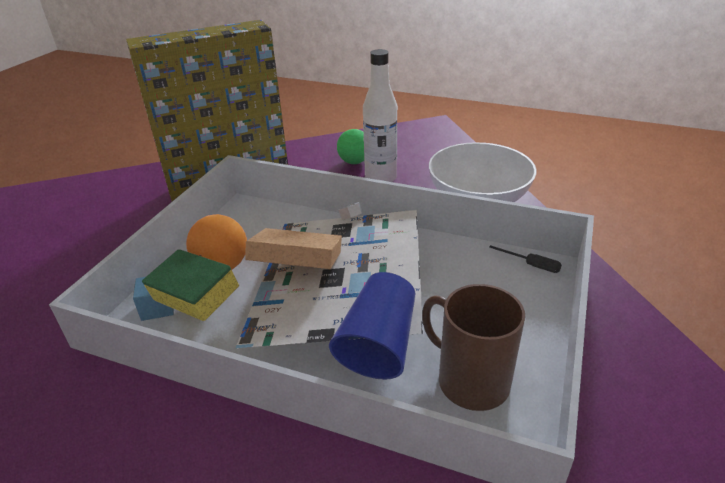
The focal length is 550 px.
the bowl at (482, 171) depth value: 100.1cm
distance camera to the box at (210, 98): 89.6cm
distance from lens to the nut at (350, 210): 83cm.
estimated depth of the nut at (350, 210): 83cm
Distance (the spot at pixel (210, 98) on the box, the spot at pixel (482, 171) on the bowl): 48.8cm
